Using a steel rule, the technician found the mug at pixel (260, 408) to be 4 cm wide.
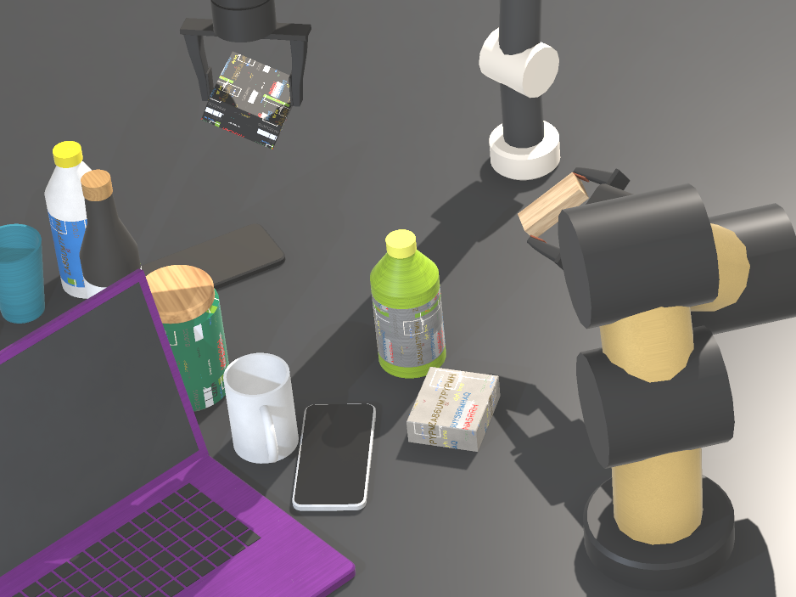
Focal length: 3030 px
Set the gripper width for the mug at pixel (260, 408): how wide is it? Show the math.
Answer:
Physical size = 4.0 cm, as given
Answer: 4.0 cm
